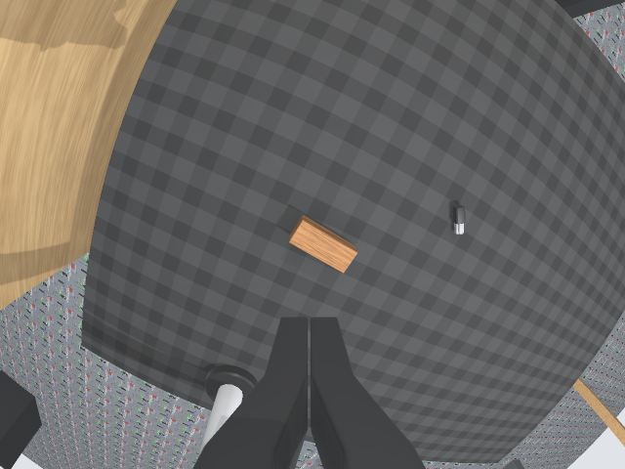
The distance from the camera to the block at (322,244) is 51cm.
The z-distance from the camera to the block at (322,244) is 51cm.
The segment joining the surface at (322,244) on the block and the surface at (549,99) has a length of 57cm.
